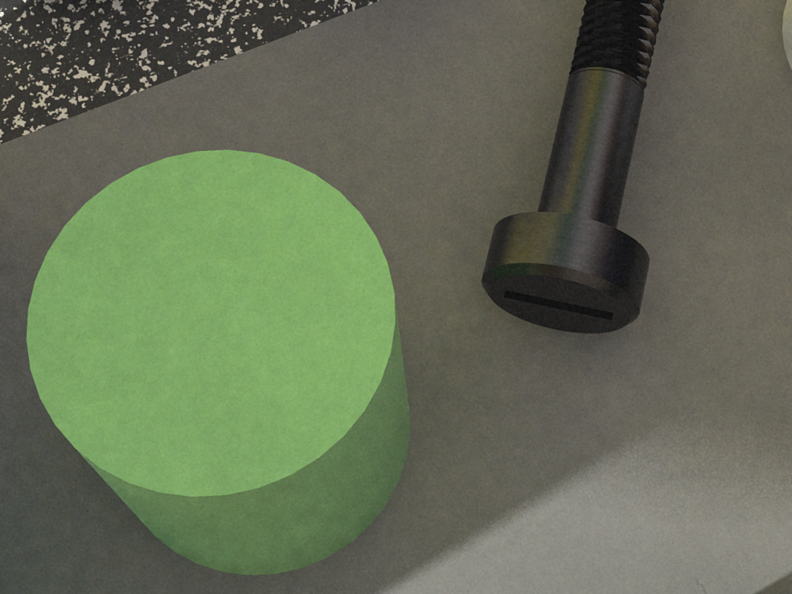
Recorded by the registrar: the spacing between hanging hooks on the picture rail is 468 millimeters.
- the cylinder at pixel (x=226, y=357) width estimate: 56 millimeters
